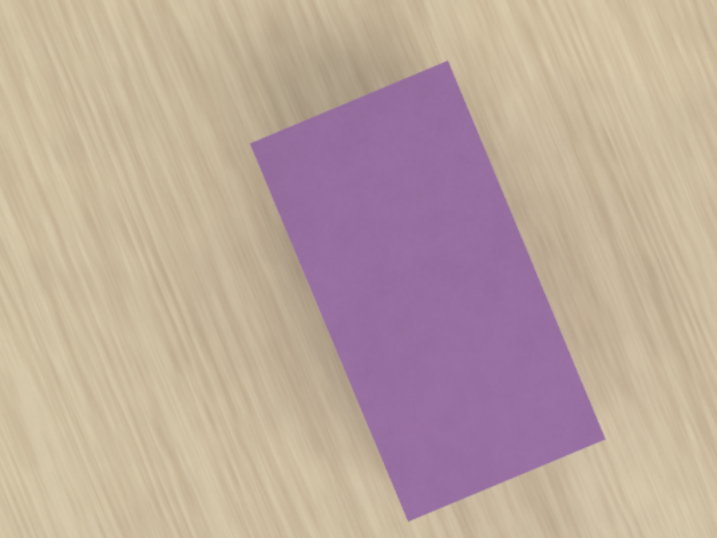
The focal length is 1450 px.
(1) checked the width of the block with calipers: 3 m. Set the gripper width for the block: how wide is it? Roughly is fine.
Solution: Roughly 3 cm. The 3 m figure must have the wrong number or unit.
